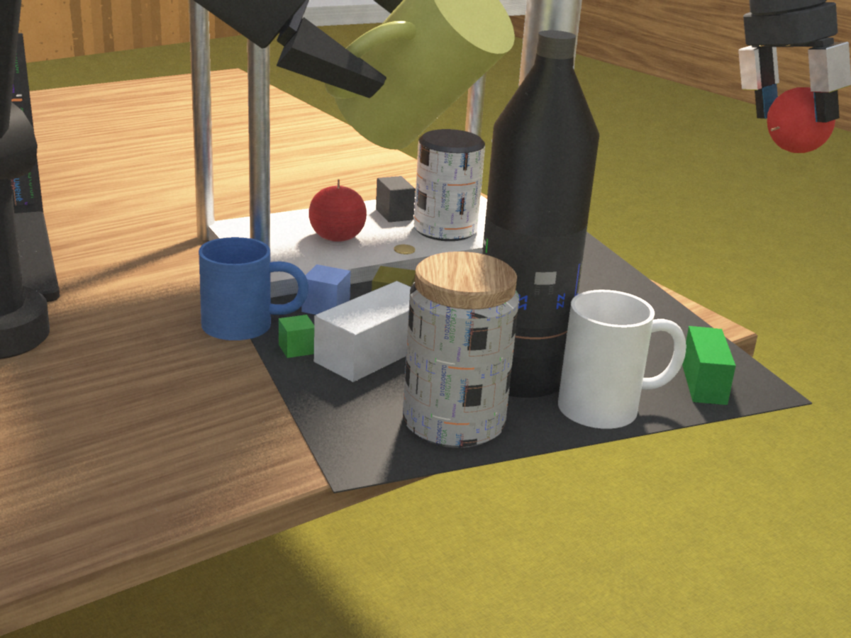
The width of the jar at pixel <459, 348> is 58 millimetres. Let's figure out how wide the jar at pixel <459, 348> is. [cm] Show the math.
Actual size ≈ 5.8 cm (your figure)
Answer: 5.8 cm
